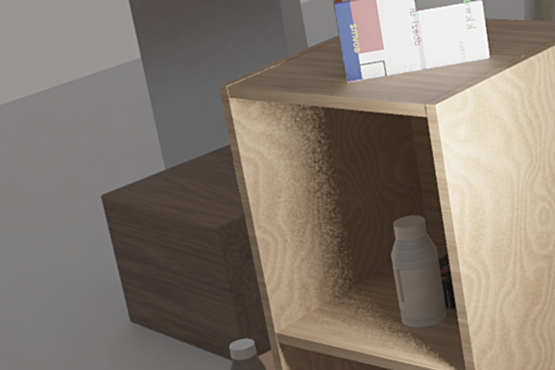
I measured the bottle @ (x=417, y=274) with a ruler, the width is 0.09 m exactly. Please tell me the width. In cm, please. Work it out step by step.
True span ≈ 9.0 cm (from the question)
No estimate is needed, so the answer is 9.0 cm.
